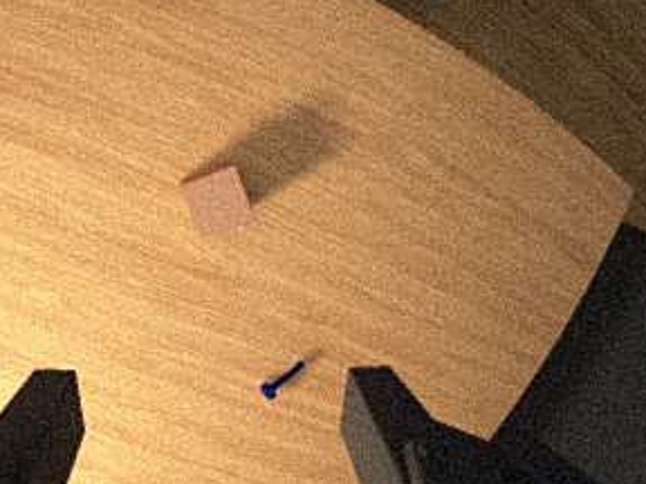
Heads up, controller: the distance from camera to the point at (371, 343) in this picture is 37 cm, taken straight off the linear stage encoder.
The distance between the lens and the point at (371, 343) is 37 cm.
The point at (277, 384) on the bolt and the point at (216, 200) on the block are 15 cm apart.
